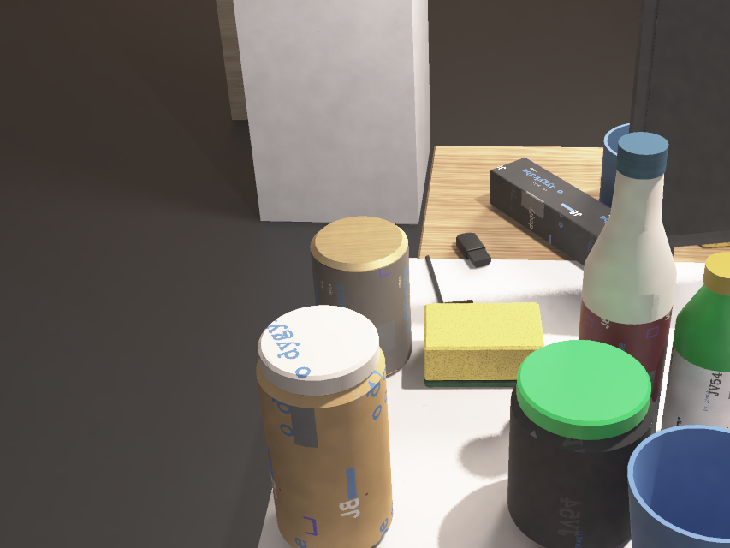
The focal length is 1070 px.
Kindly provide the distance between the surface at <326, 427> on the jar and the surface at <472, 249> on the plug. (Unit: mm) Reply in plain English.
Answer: Somewhere around 381 mm.
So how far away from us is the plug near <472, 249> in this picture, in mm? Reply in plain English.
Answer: The plug near <472, 249> sits about 968 mm away.
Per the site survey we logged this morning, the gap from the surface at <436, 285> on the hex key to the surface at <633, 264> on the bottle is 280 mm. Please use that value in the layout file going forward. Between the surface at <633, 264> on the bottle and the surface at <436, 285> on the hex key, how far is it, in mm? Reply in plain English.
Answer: The stated value is 280 mm.
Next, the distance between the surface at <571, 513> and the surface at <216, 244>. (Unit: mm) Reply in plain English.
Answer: Straight line: 1673 mm.
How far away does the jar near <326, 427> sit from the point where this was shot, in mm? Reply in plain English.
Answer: It's 624 mm away.
